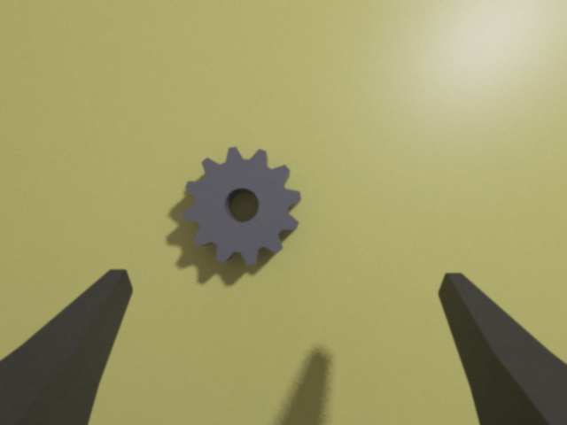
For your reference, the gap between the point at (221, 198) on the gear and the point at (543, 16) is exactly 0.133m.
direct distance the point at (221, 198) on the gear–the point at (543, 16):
0.133m.
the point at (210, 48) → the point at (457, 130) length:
0.093m.
